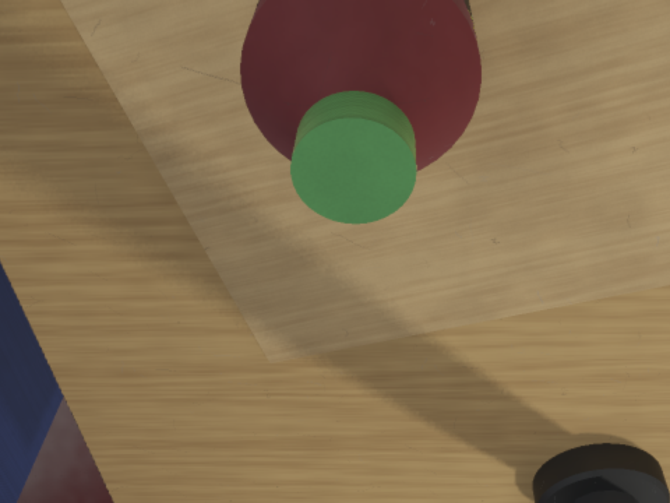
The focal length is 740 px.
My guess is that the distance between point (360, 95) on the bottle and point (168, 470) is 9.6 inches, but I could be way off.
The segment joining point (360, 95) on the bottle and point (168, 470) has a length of 16.8 inches.
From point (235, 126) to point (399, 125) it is 7.4 inches.
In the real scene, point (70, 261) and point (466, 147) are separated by 8.8 inches, point to point.
